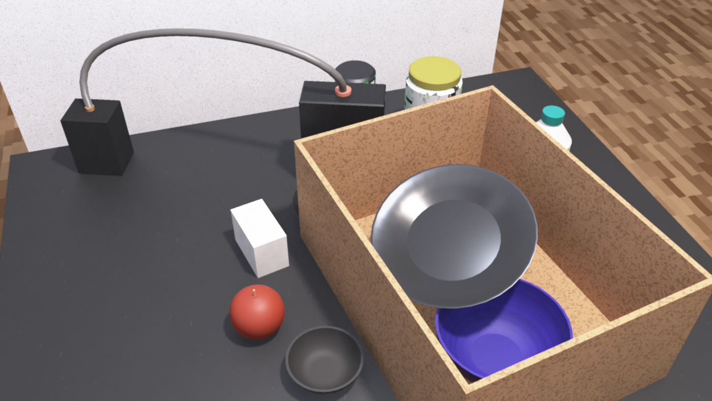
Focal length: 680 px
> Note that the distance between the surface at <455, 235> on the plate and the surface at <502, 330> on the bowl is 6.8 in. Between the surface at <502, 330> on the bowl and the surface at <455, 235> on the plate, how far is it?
I get 6.8 in.
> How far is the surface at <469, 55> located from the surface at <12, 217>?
Straight line: 48.9 in.
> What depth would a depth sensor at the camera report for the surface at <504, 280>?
It's 40.8 in away.
